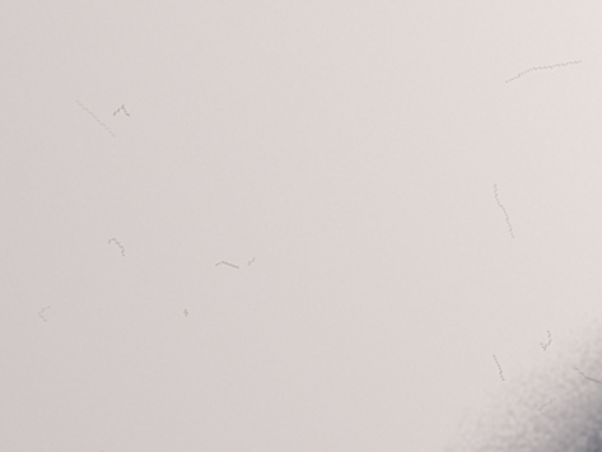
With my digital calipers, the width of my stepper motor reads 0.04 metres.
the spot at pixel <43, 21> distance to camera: 0.226 metres
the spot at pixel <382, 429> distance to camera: 0.214 metres
